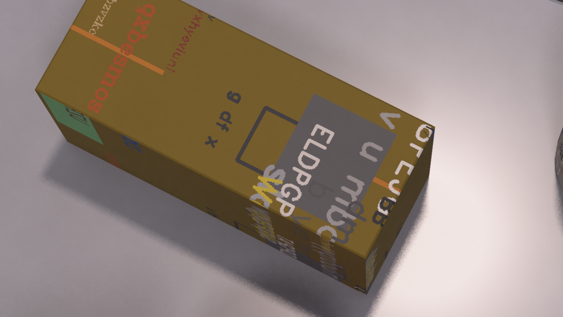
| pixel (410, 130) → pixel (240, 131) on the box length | 7 cm. |
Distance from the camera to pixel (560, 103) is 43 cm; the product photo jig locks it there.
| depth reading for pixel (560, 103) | 43 cm. |
